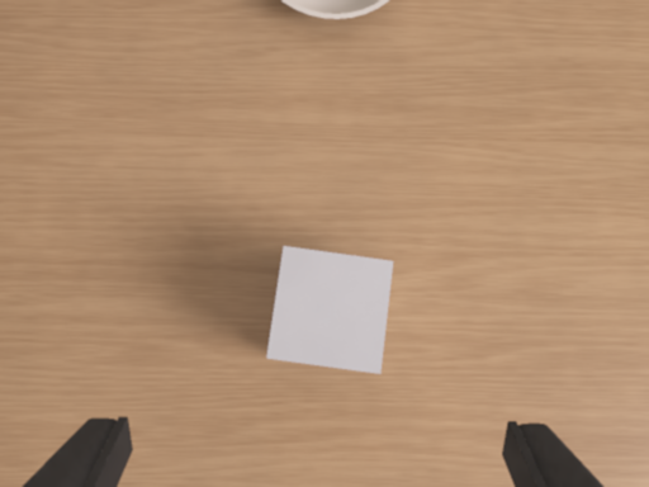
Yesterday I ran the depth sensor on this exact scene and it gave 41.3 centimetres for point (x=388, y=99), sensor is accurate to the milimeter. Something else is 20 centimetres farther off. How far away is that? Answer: 61.3 centimetres
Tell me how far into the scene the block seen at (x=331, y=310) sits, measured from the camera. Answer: 31.9 centimetres
